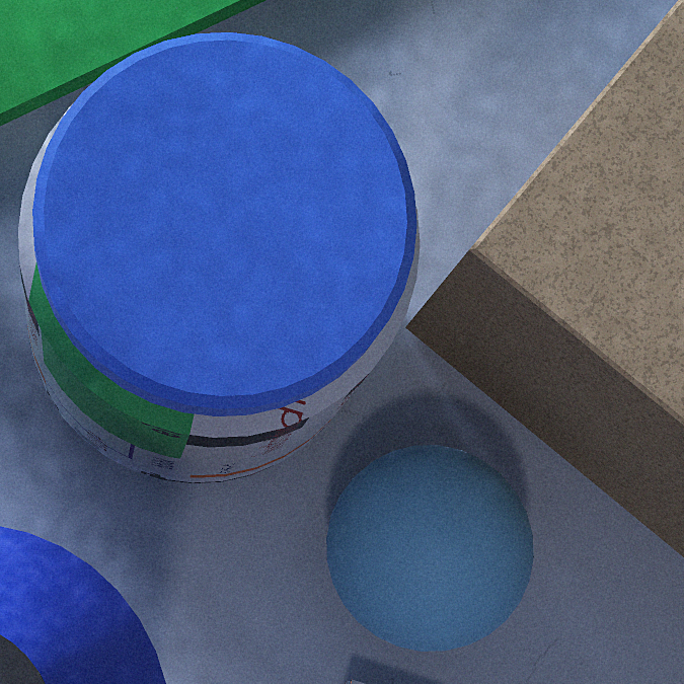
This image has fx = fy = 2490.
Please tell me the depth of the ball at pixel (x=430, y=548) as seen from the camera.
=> 49.9 centimeters
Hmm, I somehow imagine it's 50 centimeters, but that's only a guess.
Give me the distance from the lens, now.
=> 49.9 centimeters
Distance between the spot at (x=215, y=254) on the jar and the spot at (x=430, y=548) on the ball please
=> 9.6 centimeters
